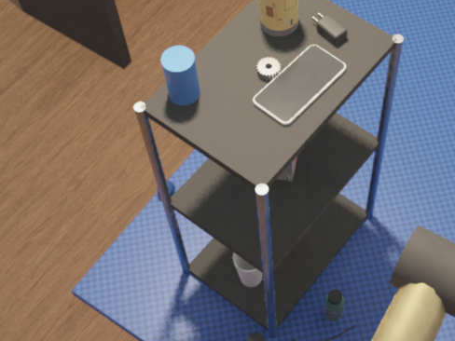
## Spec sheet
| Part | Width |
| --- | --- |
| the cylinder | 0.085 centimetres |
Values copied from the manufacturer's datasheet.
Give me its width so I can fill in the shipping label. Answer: 0.085 centimetres can't be right. It looks like about 4.8 centimetres.
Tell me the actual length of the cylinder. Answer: 9.6 centimetres, roughly.
